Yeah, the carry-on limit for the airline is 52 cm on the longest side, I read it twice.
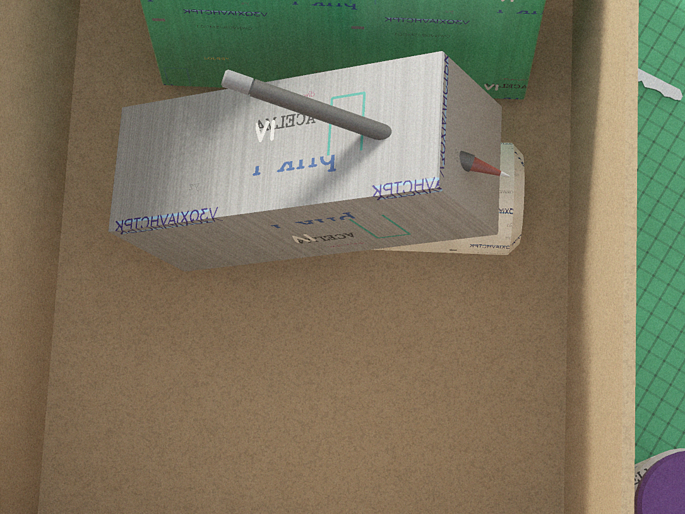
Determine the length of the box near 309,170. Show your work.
Depth ≈ 84.2 cm
Endpoints: (114, 184), (500, 139)
Apparent size = √((500 - 114)² + (184 - 139)²) = 389 px
Focal length ≈ 1640 px
True size = depth · apparent size / focal length = 84.2 · 389 / 1640 = 20.0 cm
